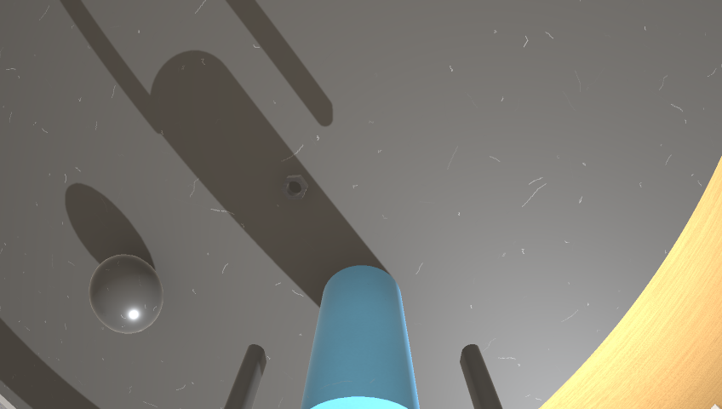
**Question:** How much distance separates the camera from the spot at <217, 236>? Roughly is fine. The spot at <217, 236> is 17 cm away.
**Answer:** 17 cm

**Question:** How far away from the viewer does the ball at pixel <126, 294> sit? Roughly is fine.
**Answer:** 14 cm

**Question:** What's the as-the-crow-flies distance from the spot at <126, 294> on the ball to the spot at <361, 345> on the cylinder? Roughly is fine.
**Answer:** 11 cm

